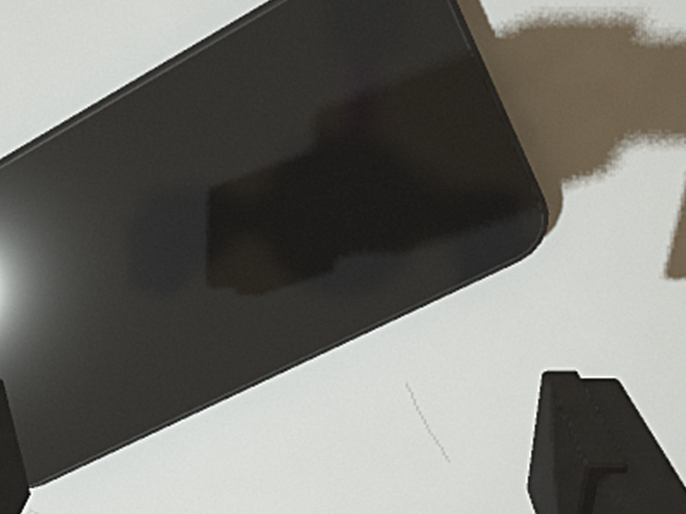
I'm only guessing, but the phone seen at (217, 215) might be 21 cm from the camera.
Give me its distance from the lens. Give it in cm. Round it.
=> 18 cm
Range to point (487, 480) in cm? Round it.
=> 21 cm
